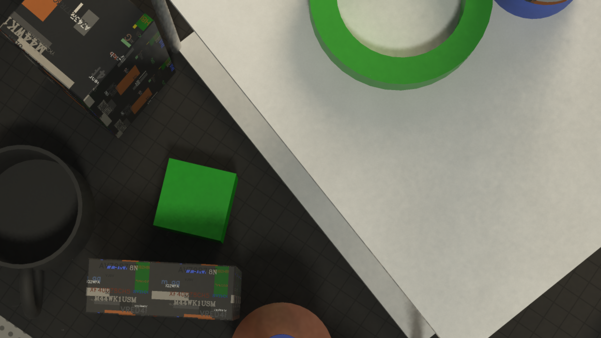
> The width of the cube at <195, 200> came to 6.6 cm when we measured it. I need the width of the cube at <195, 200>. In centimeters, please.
6.6
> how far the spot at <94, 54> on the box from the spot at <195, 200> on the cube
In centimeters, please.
22.5
